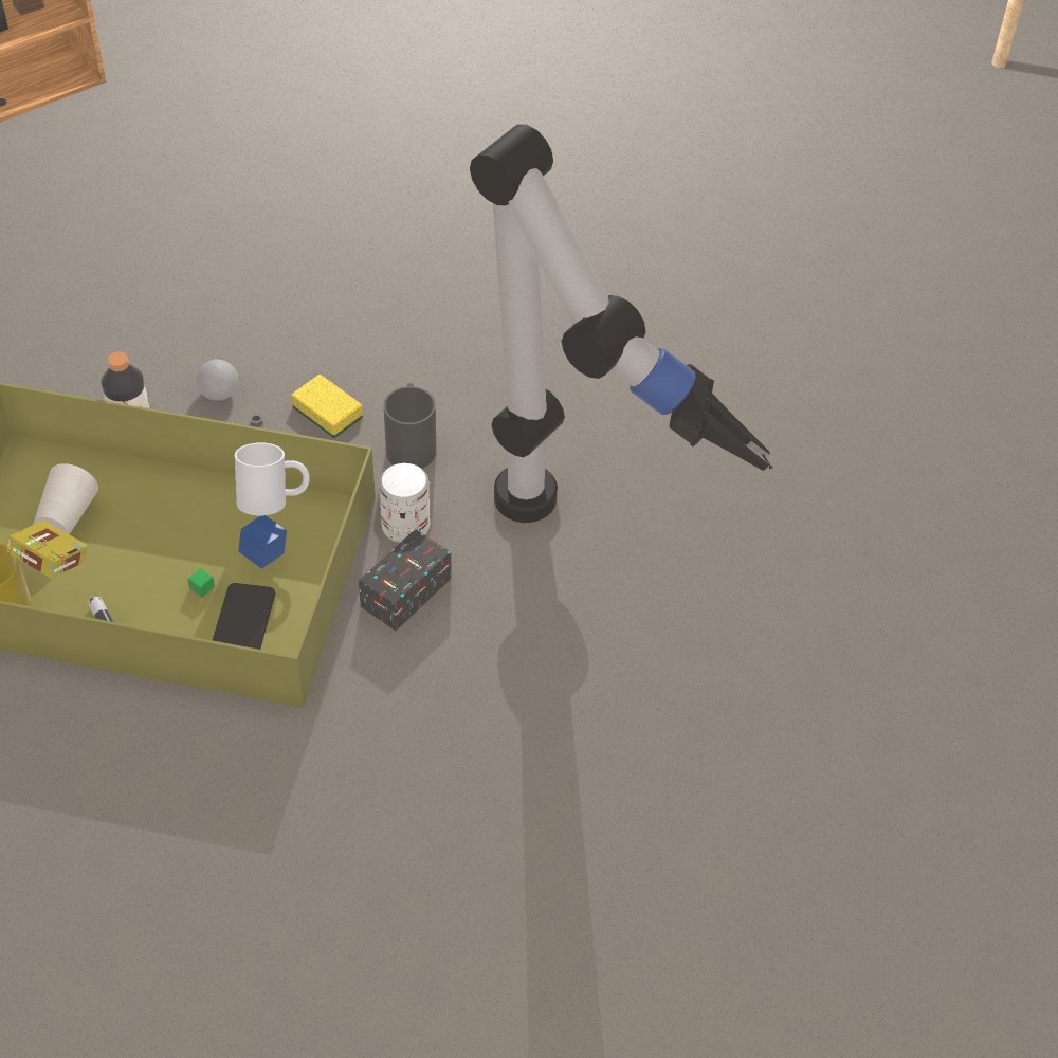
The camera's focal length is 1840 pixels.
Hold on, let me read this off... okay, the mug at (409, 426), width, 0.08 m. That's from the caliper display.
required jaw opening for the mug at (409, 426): 0.08 m
